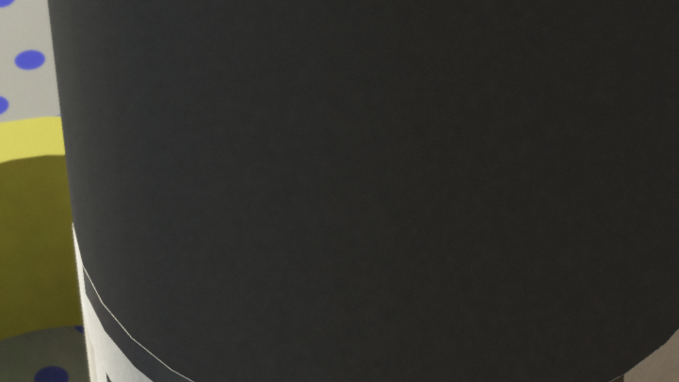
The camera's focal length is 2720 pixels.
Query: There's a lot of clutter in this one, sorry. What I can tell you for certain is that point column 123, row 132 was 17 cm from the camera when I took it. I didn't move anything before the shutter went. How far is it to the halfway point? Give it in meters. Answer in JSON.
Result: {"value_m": 0.085}
